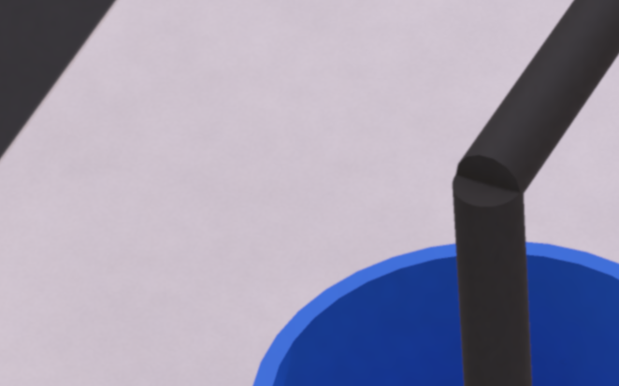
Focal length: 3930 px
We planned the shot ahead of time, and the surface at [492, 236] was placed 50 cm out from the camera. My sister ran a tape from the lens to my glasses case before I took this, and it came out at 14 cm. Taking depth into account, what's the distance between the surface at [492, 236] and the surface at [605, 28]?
~3.6 cm
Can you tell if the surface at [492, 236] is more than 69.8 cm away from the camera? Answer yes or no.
no
